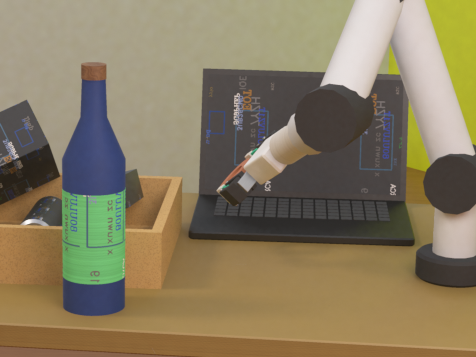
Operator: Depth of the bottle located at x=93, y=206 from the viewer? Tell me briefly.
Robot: Its depth is about 1.74 meters.
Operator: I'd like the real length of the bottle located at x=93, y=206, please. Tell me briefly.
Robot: I make the bottle located at x=93, y=206 about 0.31 meters.
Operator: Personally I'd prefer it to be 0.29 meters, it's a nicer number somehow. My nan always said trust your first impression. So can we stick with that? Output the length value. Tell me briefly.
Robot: I'd say 0.31 meters.
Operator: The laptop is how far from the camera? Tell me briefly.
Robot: About 2.31 meters from the camera.
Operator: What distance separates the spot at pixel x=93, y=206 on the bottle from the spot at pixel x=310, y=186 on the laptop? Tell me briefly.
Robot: They're about 0.63 meters apart.
